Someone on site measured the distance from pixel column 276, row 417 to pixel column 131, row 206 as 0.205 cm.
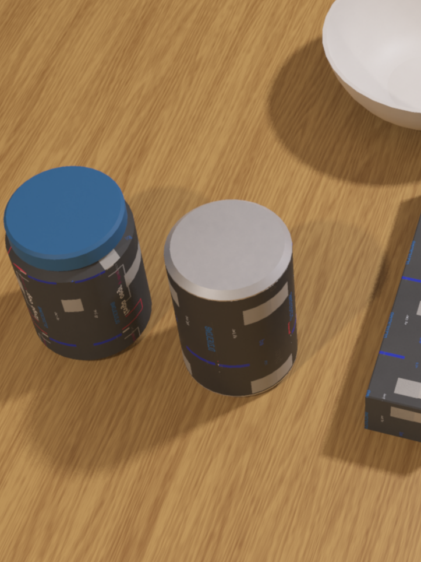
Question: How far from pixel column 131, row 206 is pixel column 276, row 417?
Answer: That 0.205 cm doesn't fit this picture. I'd estimate 0.205 meters.

